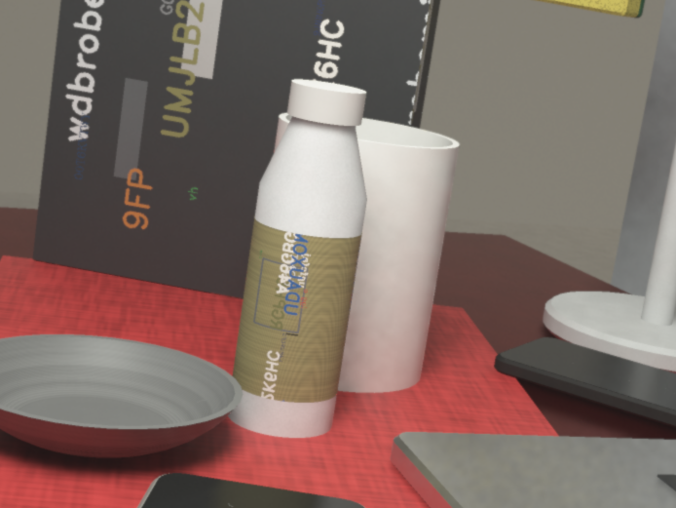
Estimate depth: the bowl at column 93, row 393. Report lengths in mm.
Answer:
579
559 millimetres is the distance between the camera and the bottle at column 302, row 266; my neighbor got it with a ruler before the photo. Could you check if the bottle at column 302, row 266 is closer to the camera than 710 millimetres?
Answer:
yes
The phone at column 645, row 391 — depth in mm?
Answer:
686
